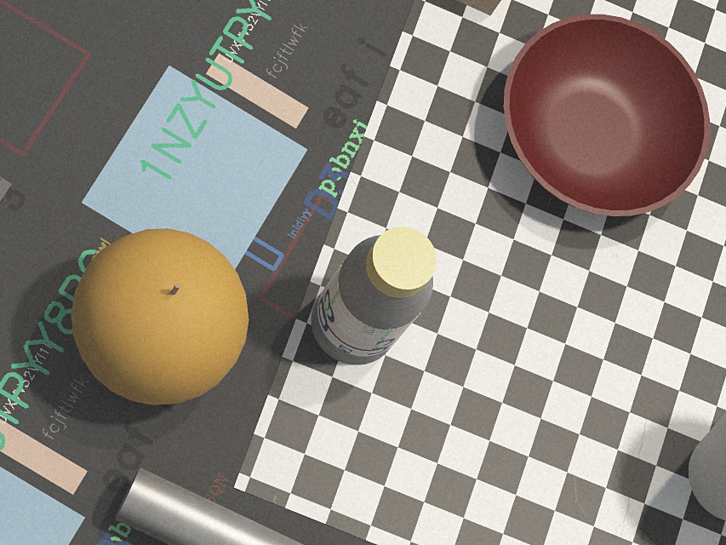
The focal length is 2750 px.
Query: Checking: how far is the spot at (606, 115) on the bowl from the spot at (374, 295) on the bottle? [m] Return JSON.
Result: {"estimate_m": 0.21}
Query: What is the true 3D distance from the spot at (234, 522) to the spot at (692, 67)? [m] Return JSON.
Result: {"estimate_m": 0.36}
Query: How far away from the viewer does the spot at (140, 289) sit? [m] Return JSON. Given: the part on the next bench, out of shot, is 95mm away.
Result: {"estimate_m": 1.24}
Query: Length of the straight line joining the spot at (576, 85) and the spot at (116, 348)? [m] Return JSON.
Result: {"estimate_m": 0.3}
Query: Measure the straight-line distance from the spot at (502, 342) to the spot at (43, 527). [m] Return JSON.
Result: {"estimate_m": 0.25}
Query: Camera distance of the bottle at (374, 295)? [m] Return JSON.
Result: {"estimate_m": 1.26}
